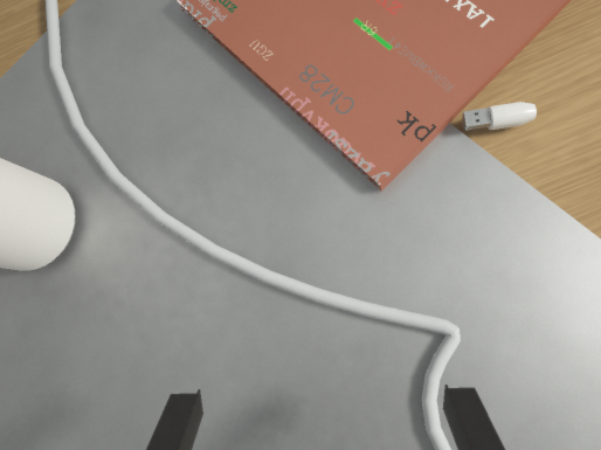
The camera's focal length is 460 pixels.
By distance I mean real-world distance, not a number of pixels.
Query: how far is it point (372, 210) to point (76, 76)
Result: I get 19.5 centimeters.
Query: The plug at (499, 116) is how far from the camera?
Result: 21.4 centimeters or so.
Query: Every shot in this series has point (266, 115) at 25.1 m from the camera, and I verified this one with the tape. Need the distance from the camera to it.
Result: I think there's been a mix-up: it looks like 25.1 centimeters, not 25.1 m.
